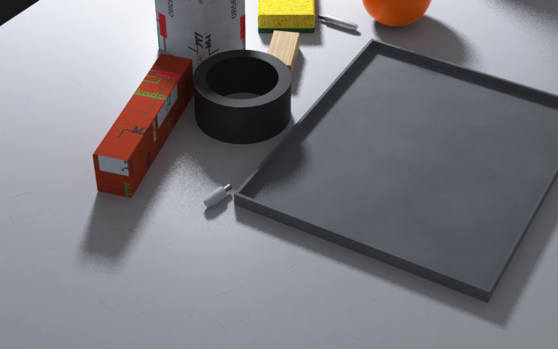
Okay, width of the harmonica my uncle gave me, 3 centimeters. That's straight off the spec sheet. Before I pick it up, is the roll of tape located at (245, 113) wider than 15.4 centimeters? nope
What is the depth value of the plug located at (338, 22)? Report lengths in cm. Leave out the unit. 126.2
